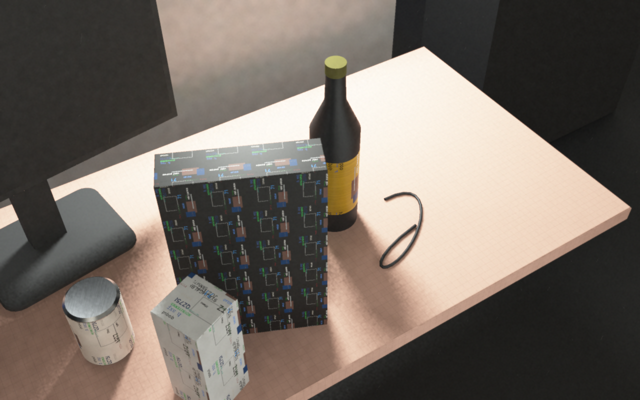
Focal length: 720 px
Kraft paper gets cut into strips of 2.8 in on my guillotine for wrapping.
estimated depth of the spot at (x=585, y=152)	96.7 in
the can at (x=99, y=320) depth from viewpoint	36.1 in
